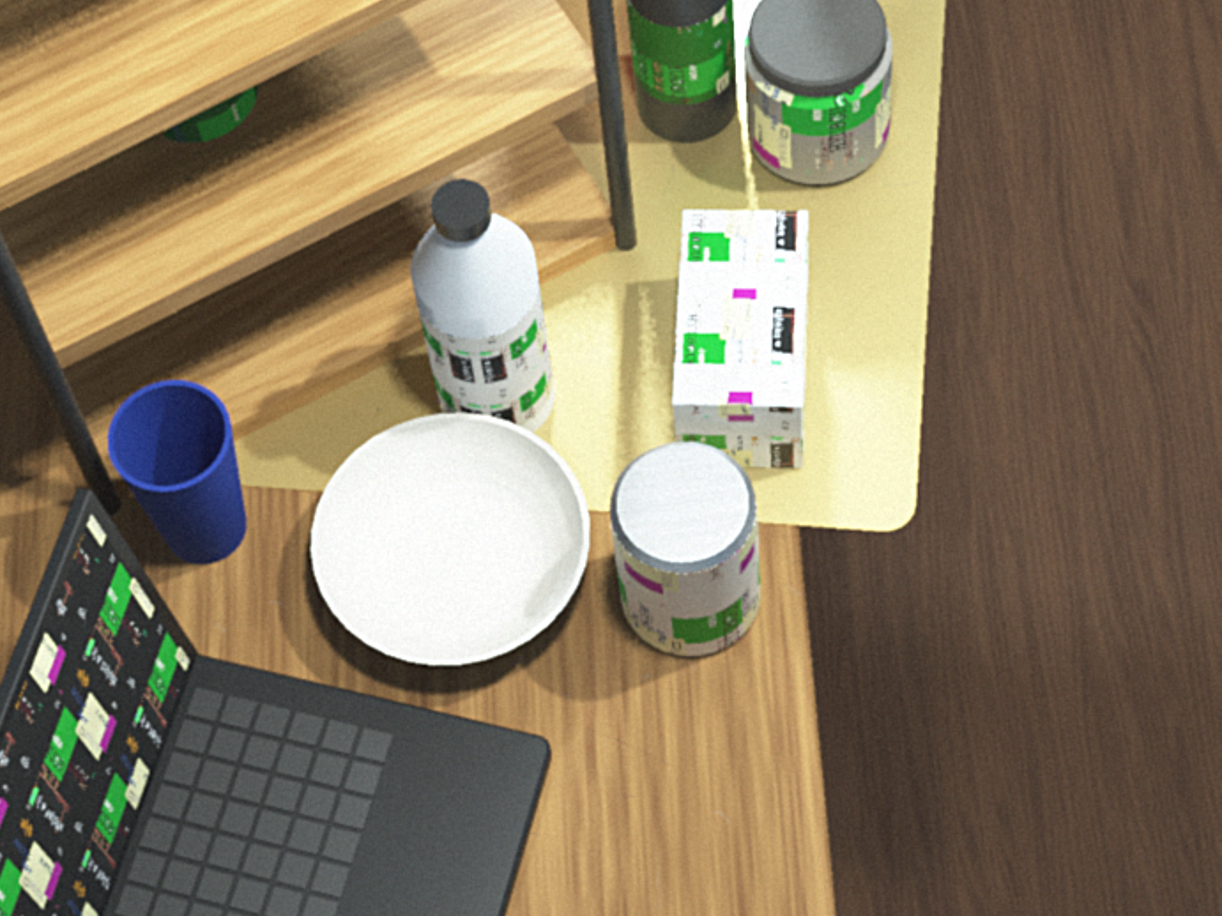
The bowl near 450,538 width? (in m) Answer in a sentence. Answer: The bowl near 450,538 has a width of 0.15 meters.
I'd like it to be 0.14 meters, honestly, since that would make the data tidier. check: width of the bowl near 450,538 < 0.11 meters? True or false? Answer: False.
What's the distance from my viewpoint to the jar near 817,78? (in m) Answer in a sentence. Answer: In camera coordinates, the jar near 817,78 has a depth of 1.63 meters.
